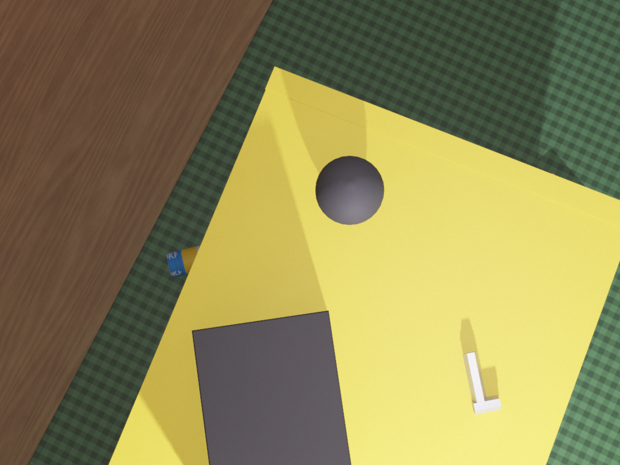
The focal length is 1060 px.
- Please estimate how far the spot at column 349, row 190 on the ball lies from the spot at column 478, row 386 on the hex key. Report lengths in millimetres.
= 150
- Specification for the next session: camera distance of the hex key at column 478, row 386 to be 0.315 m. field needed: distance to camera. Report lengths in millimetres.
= 674
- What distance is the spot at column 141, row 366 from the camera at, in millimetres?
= 1079
